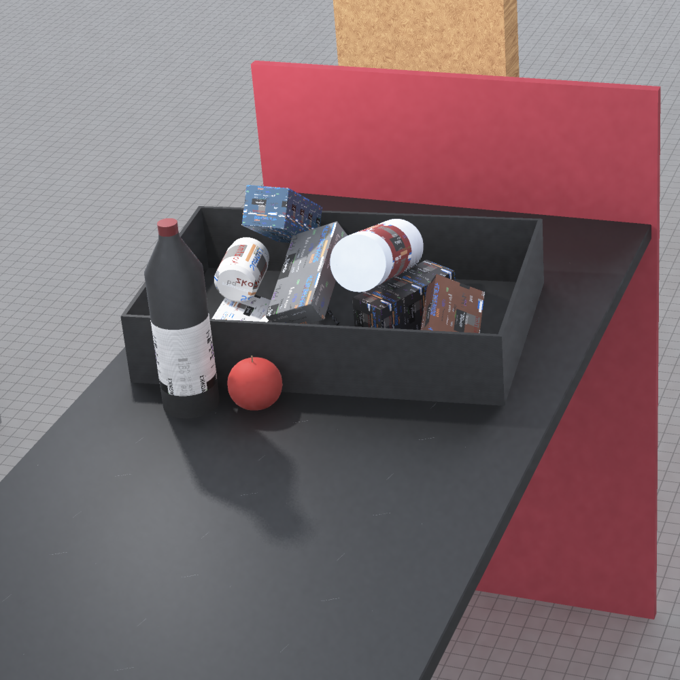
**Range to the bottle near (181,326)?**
About 9.1 feet.

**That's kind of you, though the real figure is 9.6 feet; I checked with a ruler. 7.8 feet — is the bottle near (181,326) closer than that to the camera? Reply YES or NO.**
NO

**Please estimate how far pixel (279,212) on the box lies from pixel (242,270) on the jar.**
Straight line: 0.4 feet.

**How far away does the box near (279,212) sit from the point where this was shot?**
That's 10.2 feet.

